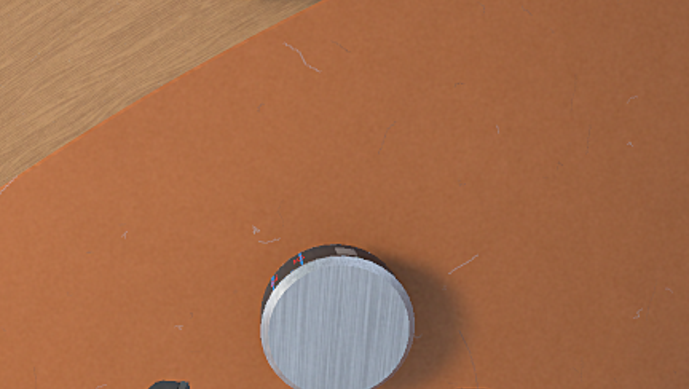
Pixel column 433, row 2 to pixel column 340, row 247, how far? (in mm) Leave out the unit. 149
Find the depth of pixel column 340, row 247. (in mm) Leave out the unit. 340
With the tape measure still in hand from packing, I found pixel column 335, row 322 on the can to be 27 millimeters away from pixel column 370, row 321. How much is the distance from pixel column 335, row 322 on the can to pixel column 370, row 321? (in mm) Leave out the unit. 27
